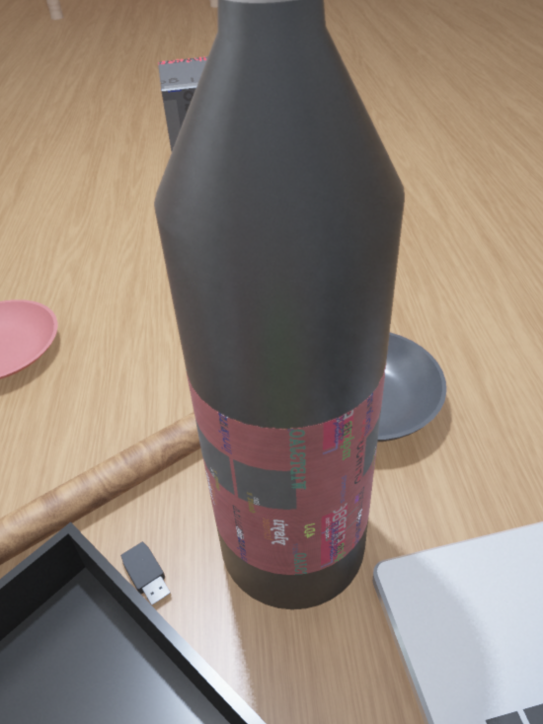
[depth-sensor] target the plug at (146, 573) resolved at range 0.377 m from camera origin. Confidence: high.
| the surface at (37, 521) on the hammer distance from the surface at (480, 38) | 1.253 m |
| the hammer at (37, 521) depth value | 0.388 m |
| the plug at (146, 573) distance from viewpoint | 0.377 m |
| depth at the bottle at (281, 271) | 0.193 m |
